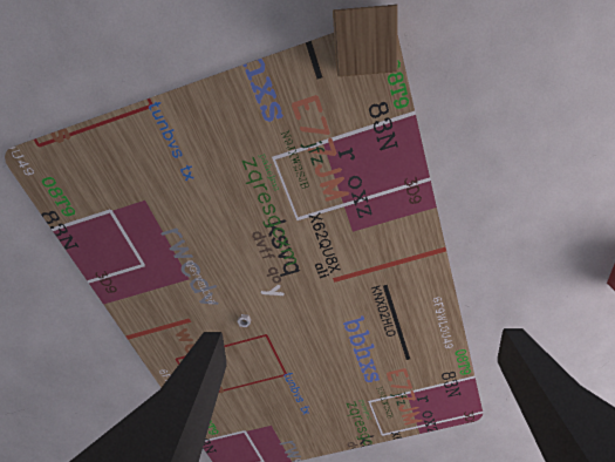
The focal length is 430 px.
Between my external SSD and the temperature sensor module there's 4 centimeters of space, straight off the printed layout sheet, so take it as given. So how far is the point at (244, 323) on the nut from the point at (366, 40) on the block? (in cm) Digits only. 24.5
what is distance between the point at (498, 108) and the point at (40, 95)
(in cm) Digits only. 30.9
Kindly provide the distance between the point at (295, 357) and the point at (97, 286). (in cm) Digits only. 17.8
